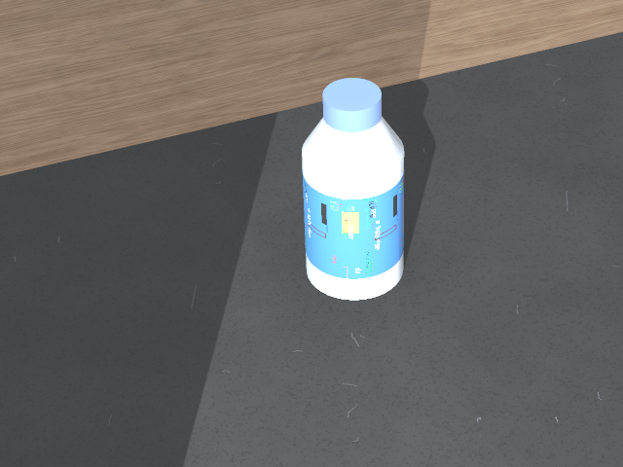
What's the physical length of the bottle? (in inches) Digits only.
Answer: 4.8
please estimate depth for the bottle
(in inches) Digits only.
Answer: 34.6
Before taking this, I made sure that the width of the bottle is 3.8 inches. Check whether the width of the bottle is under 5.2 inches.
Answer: yes
